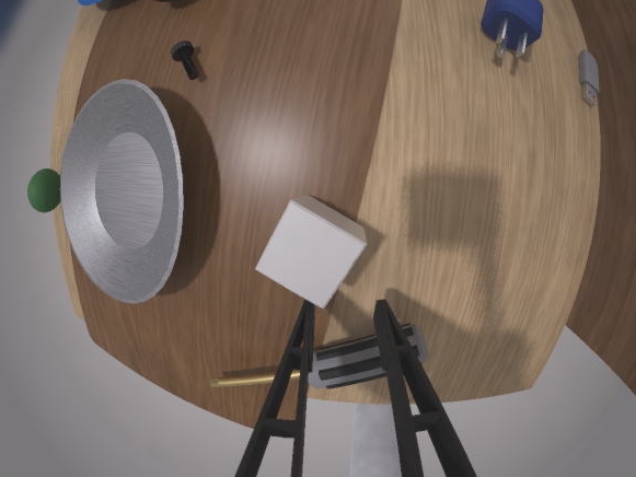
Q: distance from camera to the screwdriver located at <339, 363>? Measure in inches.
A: 4.9
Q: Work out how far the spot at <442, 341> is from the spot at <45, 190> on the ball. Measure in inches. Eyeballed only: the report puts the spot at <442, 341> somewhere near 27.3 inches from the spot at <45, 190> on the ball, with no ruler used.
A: 13.4
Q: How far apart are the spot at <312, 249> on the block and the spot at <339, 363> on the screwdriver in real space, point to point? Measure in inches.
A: 2.8
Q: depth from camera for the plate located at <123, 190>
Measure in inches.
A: 5.4
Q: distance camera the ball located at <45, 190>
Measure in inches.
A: 4.9
